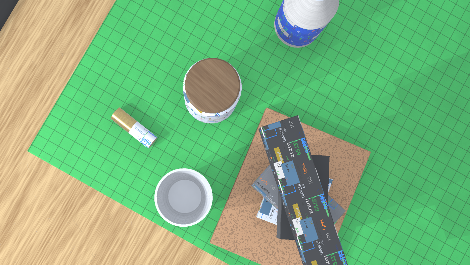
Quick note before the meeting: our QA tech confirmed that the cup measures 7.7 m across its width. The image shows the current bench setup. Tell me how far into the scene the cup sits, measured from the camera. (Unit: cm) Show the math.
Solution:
7.7 m can't be right, so I'll go by the picture.
Actual size: about 7.7 cm
Edge pixels: (154, 197), (212, 197)
Size in the image = 212 - 154 = 58 px
Focal length: about 730 px
Depth = focal length * actual size / size in the image = 730 * 7.7 / 58 = 96.9 cm
